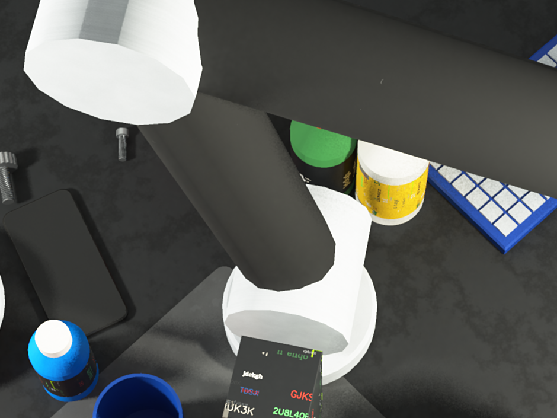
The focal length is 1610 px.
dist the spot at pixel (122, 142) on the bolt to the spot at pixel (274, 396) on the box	38.6 cm.
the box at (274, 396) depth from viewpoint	130.1 cm.
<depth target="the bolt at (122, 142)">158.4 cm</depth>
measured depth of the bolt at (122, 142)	158.4 cm.
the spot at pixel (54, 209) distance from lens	155.9 cm.
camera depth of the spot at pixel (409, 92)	101.8 cm.
